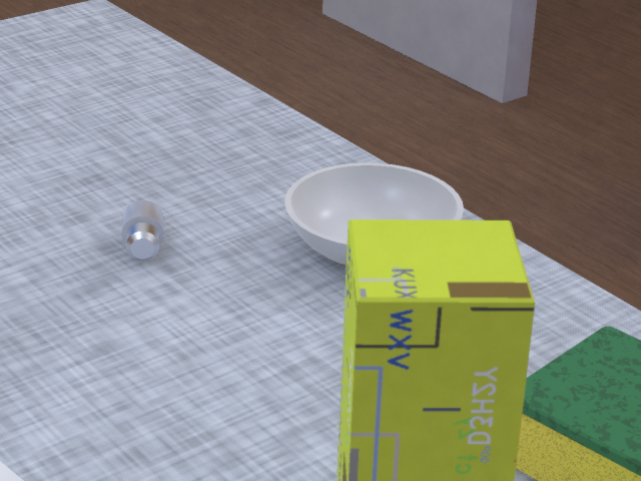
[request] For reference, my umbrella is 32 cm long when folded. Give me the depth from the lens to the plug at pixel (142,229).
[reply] ~72.9 cm.
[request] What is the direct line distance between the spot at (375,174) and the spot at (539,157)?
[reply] ~222.2 cm.
